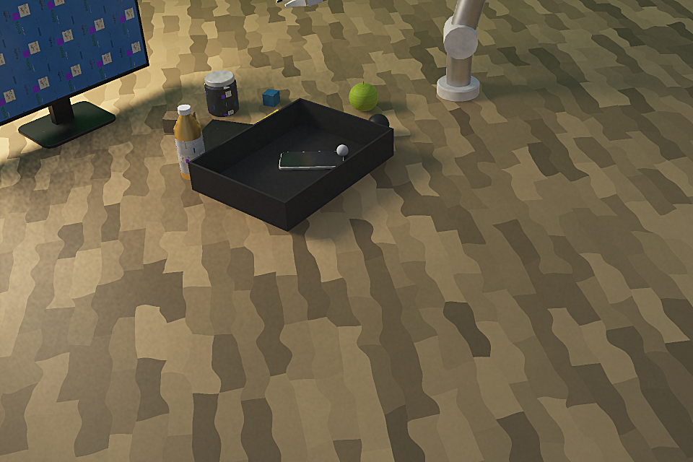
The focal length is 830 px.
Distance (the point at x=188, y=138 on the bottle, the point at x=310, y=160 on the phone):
30 cm.
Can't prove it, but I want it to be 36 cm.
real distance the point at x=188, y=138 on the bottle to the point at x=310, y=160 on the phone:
30 cm.
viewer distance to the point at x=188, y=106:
192 cm.
